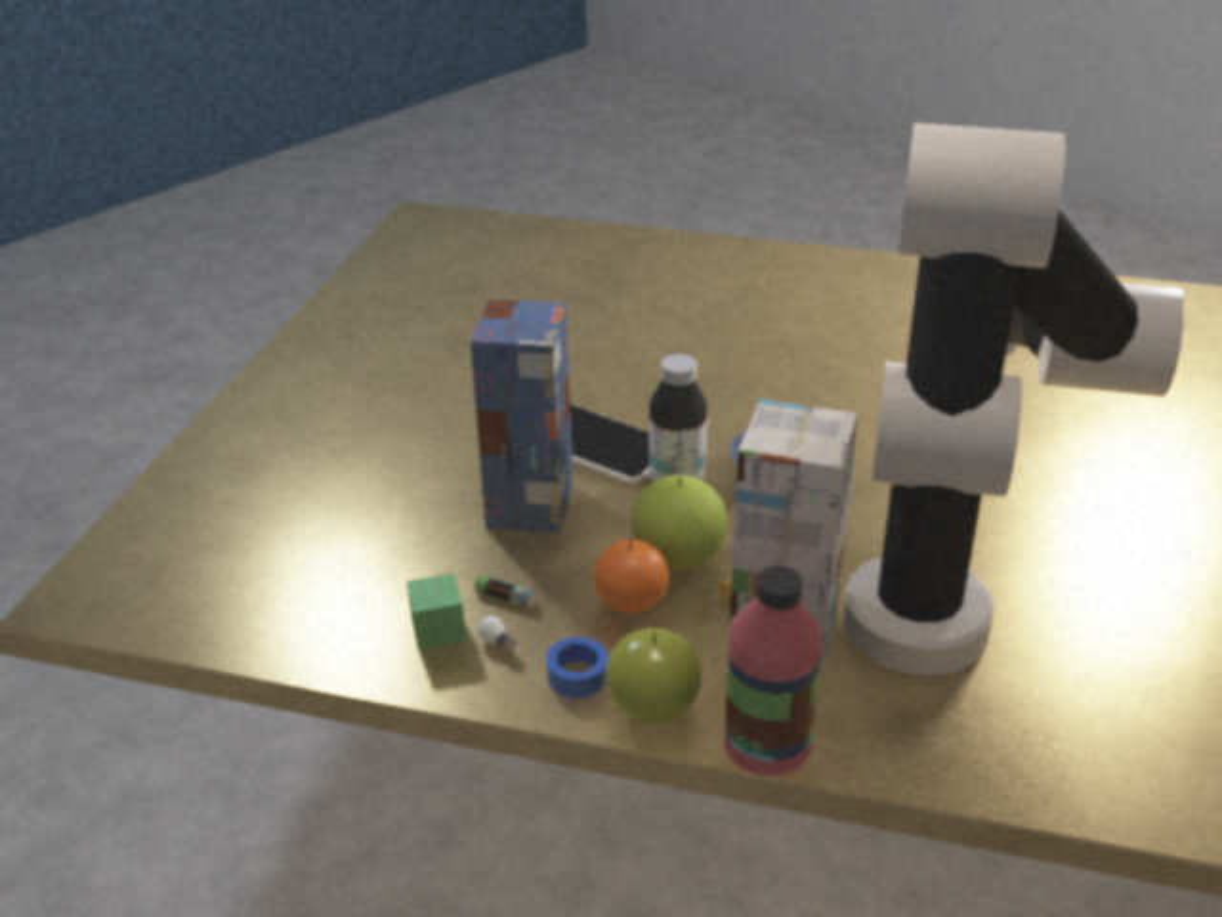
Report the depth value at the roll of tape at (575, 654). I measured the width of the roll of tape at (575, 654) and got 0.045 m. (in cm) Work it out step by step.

True size = 4.5 cm (given)
Edges: (547, 666), (606, 666)
Size in pixels = 606 - 547 = 59 px
Focal length ≈ 1370 px
Distance = focal length · true size / size in pixels = 1370 · 4.5 / 59 = 104.5 cm
